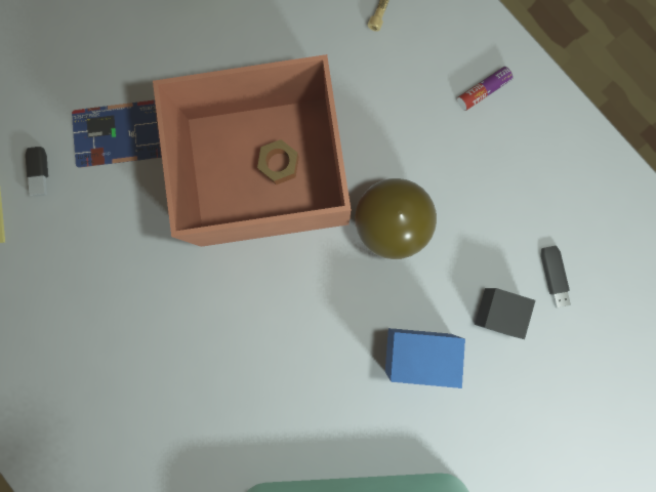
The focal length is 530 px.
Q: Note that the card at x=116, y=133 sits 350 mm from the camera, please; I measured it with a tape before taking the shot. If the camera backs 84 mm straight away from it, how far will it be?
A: 434 mm
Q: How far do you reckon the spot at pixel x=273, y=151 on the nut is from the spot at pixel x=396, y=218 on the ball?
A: 95 mm
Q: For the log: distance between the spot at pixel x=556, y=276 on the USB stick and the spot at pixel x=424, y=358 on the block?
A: 104 mm
